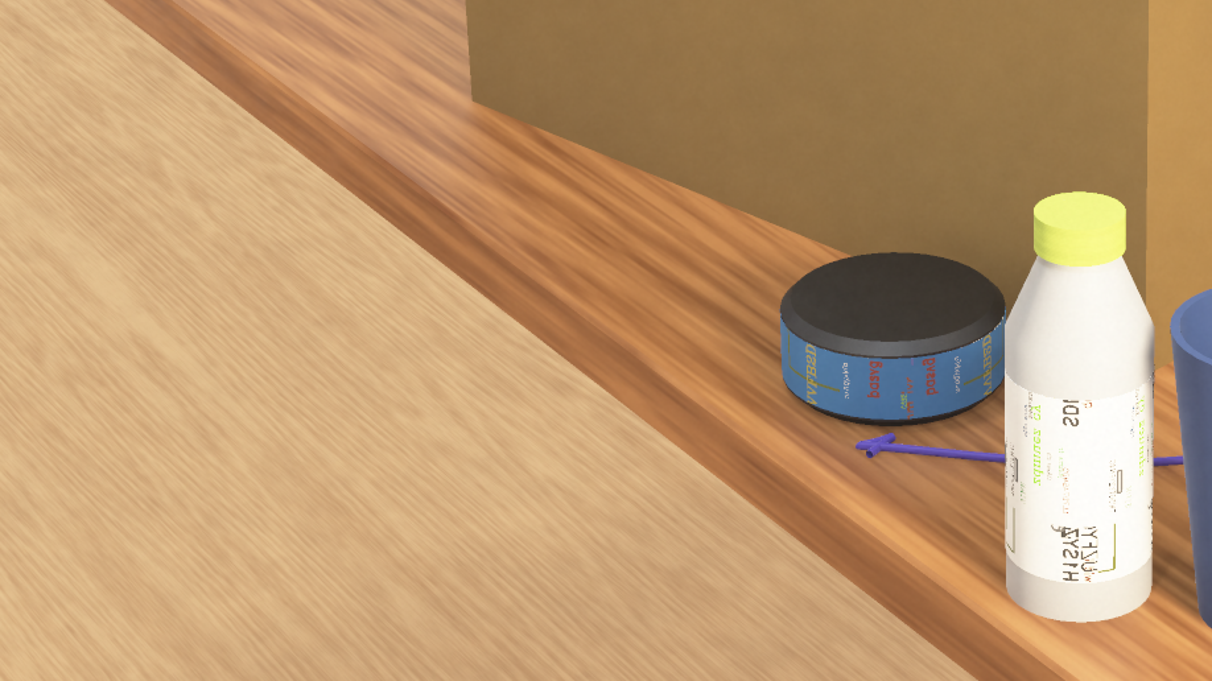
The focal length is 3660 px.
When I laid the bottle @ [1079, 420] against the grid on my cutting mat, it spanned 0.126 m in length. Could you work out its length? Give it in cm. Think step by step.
Actual size = 12.6 cm (given)
No estimate is needed, so the answer is 12.6 cm.
